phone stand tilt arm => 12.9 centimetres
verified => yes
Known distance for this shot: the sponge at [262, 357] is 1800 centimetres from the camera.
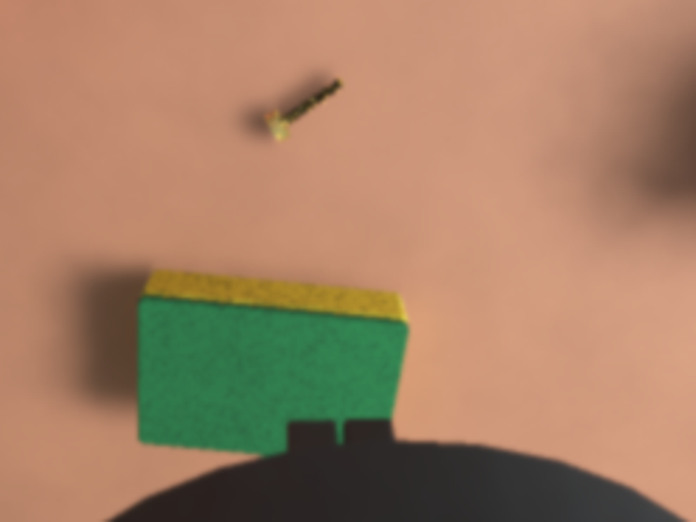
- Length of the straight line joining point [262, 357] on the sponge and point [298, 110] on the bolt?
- 10.2 centimetres
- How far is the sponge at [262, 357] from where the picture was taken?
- About 30.2 centimetres, going by the photo. Is 1800 centimetres a typo?
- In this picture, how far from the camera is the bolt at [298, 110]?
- 29.3 centimetres
